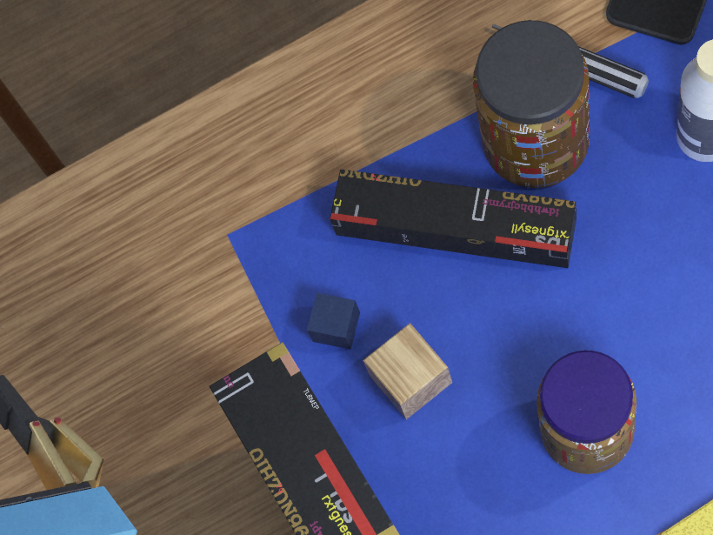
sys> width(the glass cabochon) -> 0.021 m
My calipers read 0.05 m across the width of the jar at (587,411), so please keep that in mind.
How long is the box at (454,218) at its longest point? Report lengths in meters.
0.14 m end to end.
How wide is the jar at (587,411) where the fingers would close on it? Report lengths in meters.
0.05 m wide.
